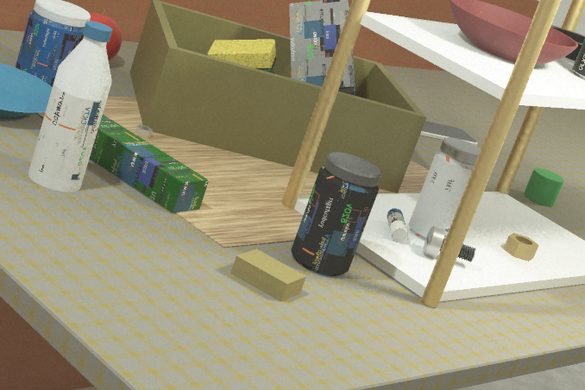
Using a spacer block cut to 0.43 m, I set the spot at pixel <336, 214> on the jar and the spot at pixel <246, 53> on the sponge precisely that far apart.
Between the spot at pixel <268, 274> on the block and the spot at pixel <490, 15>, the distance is 0.53 m.
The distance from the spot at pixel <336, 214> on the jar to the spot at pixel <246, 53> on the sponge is 0.43 m.
